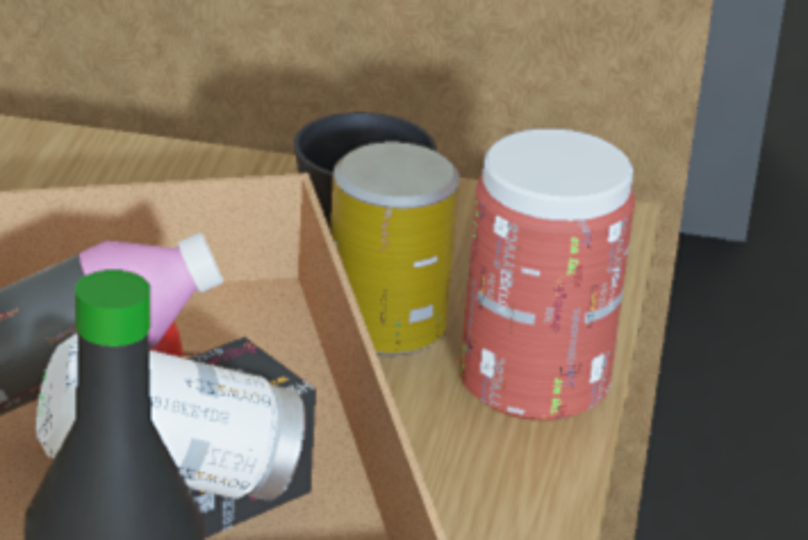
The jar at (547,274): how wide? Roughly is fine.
9 cm or so.
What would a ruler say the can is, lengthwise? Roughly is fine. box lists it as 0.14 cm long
0.14 cm can't be right. It looks like about 13 cm.
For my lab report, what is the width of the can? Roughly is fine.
Approximately 7 cm.
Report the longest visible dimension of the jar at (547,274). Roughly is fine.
My estimate is 16 cm.
